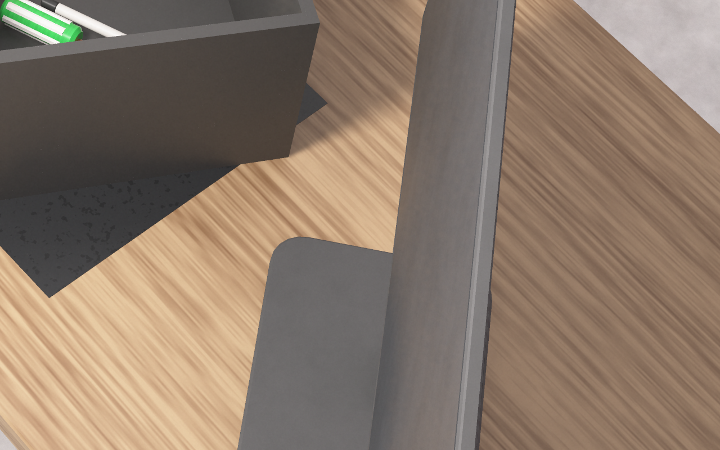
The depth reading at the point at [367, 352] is 123.5 cm.
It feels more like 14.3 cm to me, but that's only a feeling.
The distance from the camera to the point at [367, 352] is 123.5 cm.
